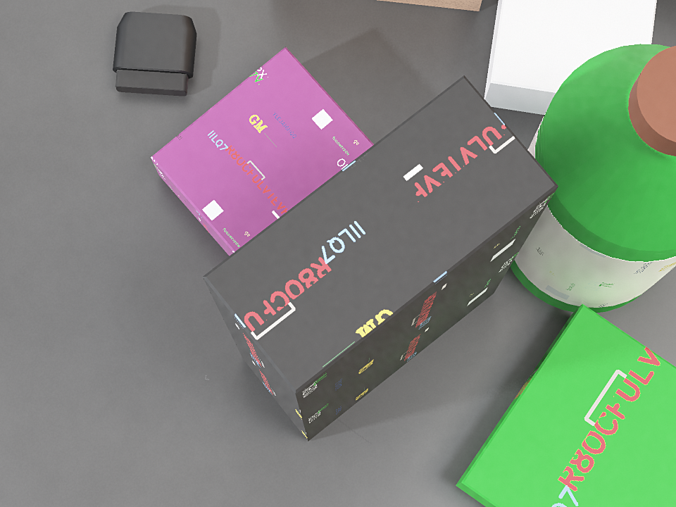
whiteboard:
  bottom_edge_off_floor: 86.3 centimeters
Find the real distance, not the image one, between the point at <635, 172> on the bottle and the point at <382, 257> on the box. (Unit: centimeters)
About 8.9 centimeters
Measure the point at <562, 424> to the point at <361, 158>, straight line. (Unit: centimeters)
About 18.1 centimeters
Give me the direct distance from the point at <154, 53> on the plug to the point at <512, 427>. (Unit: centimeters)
About 21 centimeters
